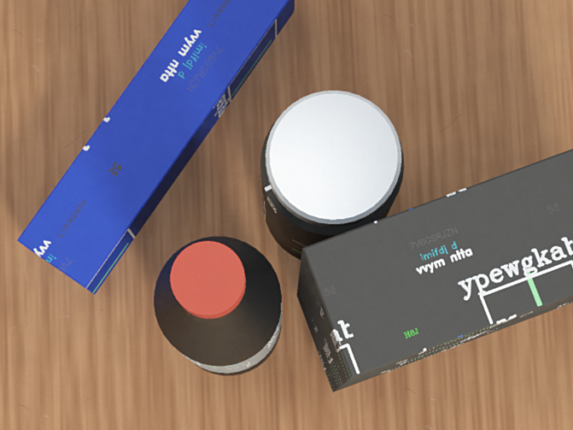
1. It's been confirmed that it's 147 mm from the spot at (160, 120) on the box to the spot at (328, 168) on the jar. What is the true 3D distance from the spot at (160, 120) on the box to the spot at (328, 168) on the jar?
It comes to 147 mm.
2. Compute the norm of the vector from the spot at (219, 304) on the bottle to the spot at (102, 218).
215 mm
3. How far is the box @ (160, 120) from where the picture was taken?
Depth: 774 mm.
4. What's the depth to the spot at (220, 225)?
That's 804 mm.
